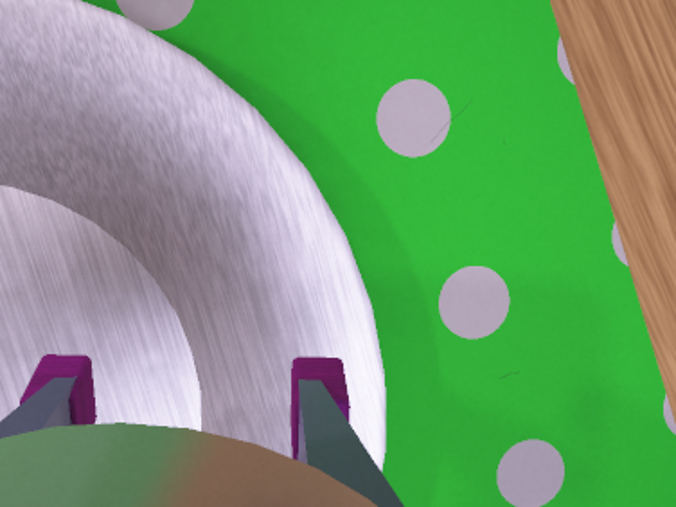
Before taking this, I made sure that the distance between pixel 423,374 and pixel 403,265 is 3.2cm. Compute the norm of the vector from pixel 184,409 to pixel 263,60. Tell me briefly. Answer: 9.6cm
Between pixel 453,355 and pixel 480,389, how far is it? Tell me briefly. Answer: Straight line: 1.3cm.
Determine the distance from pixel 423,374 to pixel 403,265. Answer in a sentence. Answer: The stated value is 3.2cm.
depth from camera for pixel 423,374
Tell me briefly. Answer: 23.4cm from the camera.
